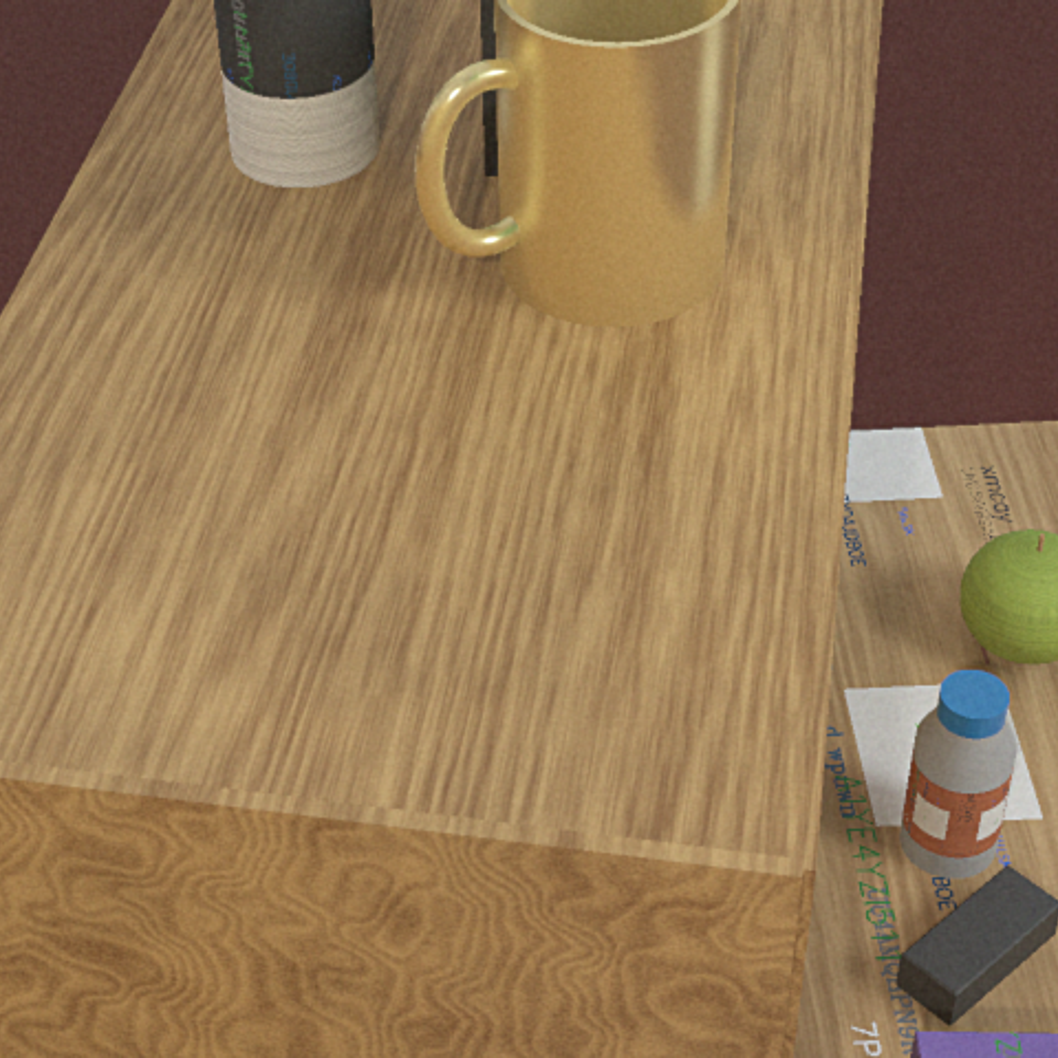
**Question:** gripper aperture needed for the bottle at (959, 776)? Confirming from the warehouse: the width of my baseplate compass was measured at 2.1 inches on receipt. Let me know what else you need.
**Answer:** 1.7 inches.

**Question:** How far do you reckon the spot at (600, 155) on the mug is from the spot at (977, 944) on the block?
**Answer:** 16.8 inches.

